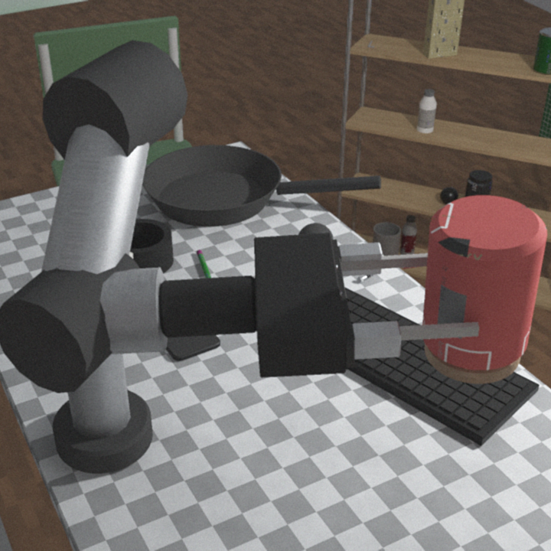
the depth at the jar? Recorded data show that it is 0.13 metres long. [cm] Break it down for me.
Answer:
Real size = 13.0 cm, as given
Endpoints: (463, 381), (494, 196)
Size in pixels = √((494 − 463)² + (381 − 196)²) = 188 px
Focal length ≈ 840 px
Distance from the camera = focal length × real size ÷ size in pixels = 840 × 13.0 ÷ 188 = 58.1 cm
